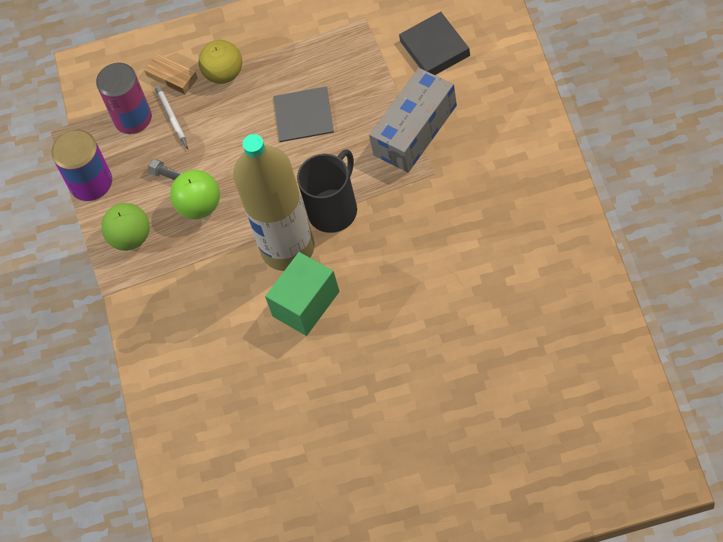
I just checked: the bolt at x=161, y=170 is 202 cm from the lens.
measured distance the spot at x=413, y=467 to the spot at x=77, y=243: 104 cm.
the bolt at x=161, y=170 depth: 202 cm.
